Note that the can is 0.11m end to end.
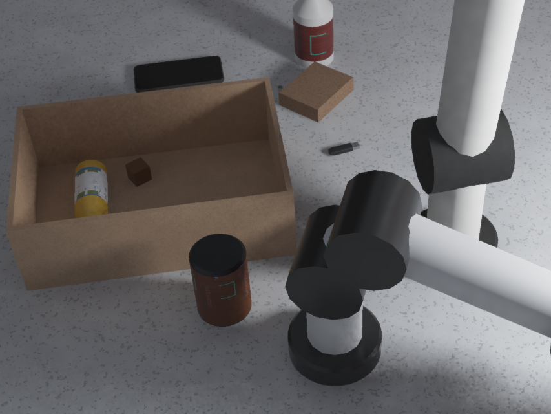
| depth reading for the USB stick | 1.36m |
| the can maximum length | 0.11m |
